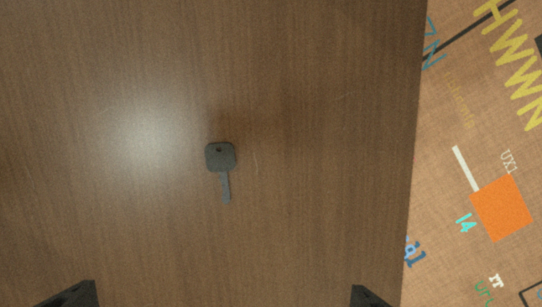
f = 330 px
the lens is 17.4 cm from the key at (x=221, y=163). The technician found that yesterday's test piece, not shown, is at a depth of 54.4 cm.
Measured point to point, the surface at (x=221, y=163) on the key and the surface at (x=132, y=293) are 10.2 cm apart.
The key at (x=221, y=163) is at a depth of 17.4 cm.
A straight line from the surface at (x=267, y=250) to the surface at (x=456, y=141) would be 12.2 cm long.
